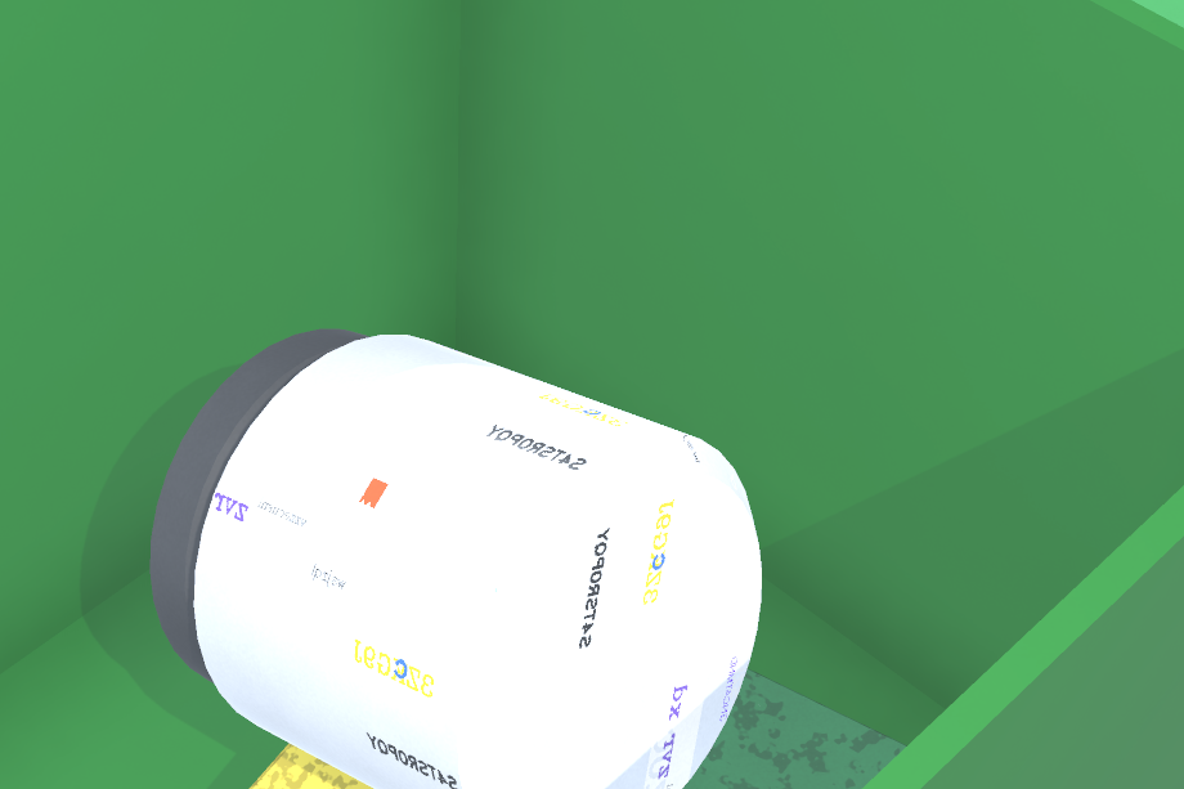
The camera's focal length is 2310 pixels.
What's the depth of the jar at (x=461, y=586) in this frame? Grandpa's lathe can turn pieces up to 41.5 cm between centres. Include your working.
Physical span ≈ 8.6 cm
Edge pixels: (350, 774), (557, 387)
Apparent span = √((557 − 350)² + (774 − 387)²) = 439 px
Depth = focal length × physical span / apparent span = 2310 × 8.6 / 439 = 45.3 cm
